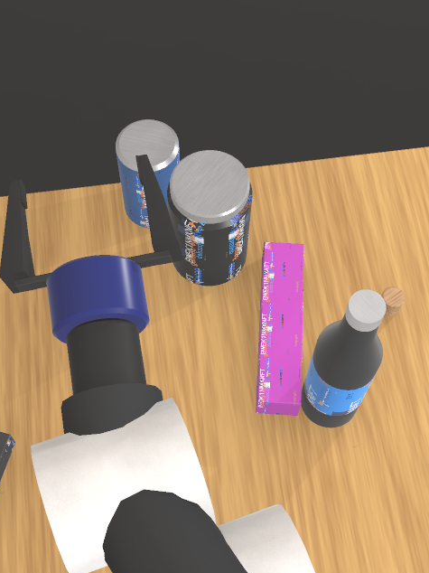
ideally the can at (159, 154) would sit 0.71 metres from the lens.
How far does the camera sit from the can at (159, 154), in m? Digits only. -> 0.893
